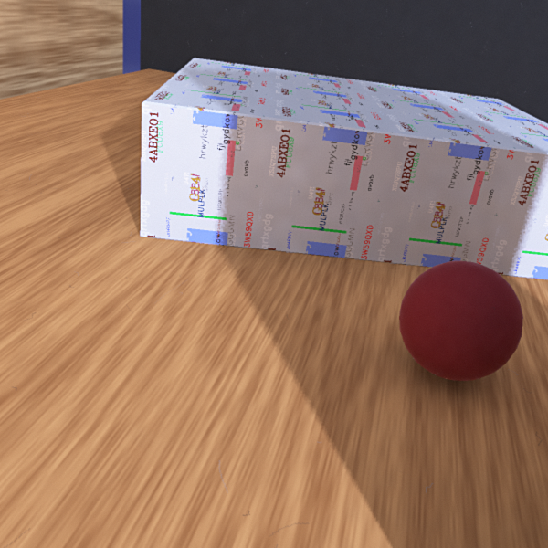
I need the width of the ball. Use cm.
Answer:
3.8cm
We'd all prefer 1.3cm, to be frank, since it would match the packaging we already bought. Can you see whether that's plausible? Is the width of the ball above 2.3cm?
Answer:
yep
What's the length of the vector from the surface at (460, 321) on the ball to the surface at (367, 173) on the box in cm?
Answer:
10.4cm
